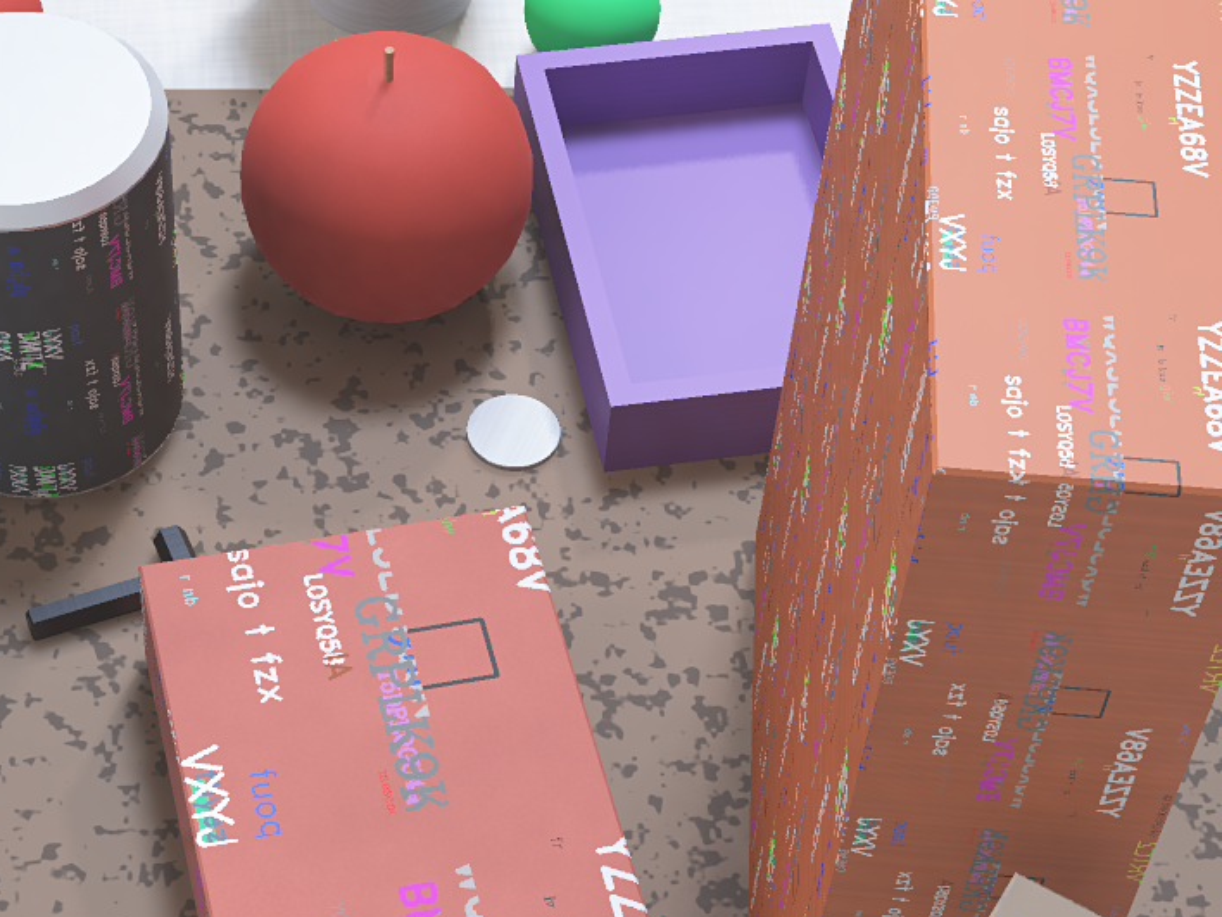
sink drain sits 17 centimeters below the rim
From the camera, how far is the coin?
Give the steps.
Actual size ≈ 2.5 cm
Edge pixels: (466, 433), (560, 433)
Apparent size = 560 − 466 = 94 px
Focal length ≈ 3080 px
Distance = focal length × actual size ÷ apparent size = 3080 × 2.5 ÷ 94 = 81.9 cm
